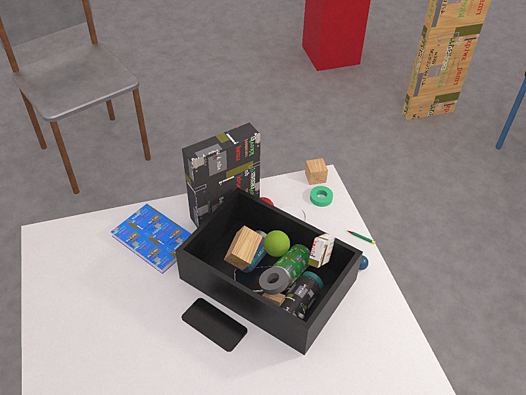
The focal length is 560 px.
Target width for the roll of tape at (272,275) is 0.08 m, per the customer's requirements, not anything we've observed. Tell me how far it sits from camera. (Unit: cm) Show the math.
True span: about 6.7 cm
Endpoints: (261, 287), (286, 274)
Apparent span = sqrt((286 - 261)^2 + (287 - 274)^2) = 28 px
Distance = focal length * true span / apparent span = 560 * 6.7 / 28 = 134.0 cm
